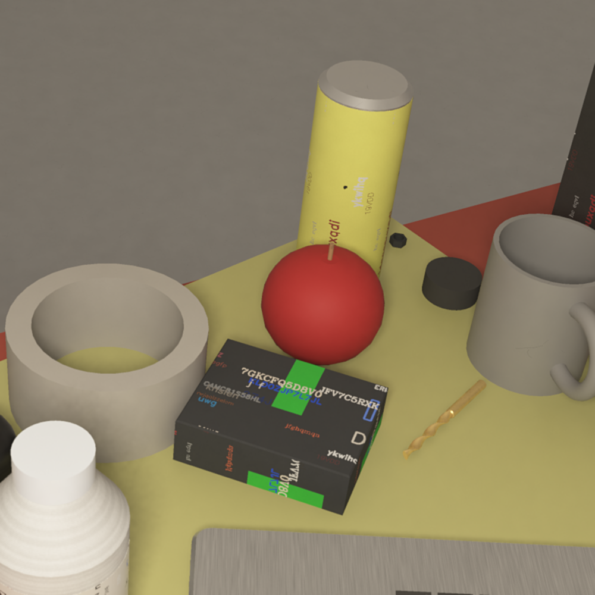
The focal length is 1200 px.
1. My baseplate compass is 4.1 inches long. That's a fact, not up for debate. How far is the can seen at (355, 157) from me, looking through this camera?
Approximately 25.8 inches
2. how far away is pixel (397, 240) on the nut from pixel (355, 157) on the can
Approximately 4.7 inches
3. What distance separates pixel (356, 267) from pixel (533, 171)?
Approximately 79.6 inches
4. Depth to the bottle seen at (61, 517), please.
Approximately 17 inches
